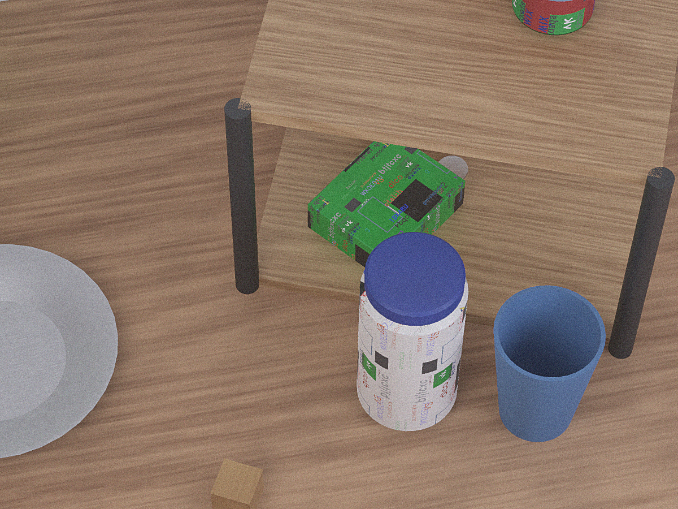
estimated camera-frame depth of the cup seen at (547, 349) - 1.38 m
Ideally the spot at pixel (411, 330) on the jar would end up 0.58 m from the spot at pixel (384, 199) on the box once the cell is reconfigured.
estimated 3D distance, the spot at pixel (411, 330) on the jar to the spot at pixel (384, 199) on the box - 0.19 m
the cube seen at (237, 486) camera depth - 1.33 m
